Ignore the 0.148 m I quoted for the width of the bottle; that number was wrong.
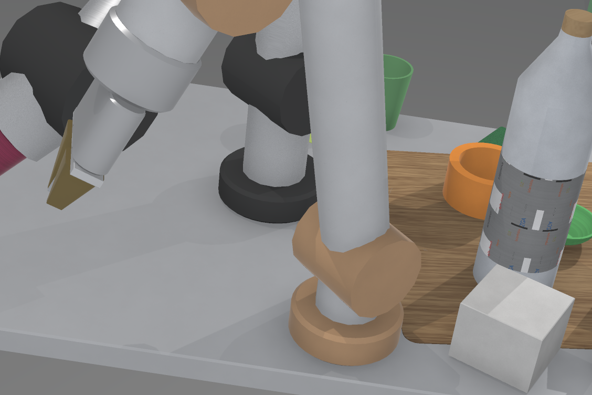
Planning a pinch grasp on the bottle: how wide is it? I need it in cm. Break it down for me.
Depth ~ 111.6 cm
Edge pixels: (503, 140), (588, 160)
Size in the image = sqrt((588 - 503)**2 + (160 - 140)**2) = 87 px
Focal length ~ 1120 px
Actual size = depth * size in the image / focal length = 111.6 * 87 / 1120 = 8.7 cm
